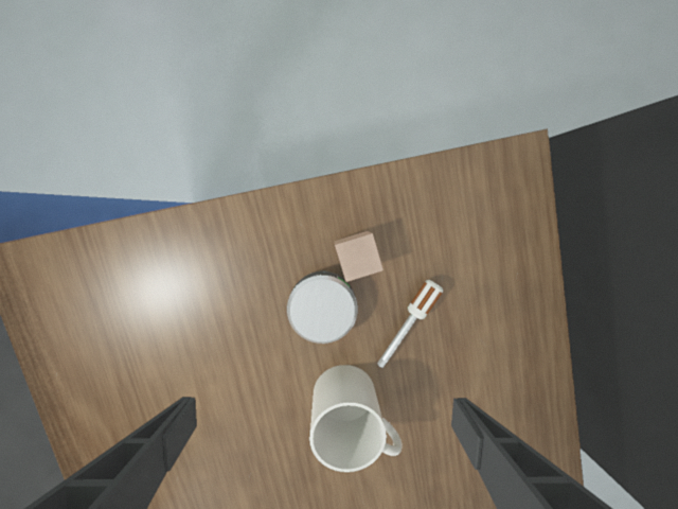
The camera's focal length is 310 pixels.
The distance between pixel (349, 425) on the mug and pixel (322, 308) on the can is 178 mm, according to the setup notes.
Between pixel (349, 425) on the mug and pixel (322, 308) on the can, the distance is 178 mm.
